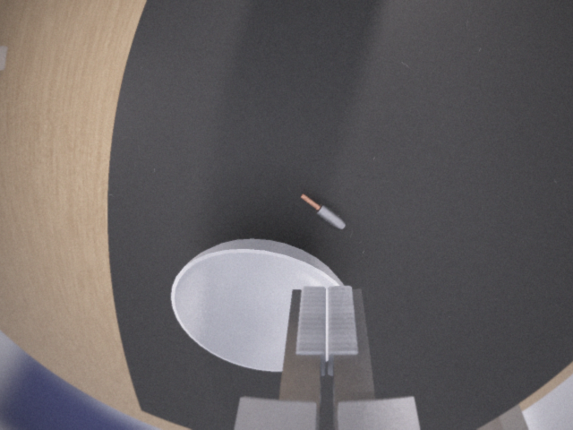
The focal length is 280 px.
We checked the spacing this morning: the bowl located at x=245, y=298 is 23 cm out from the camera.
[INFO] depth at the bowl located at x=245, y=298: 23 cm
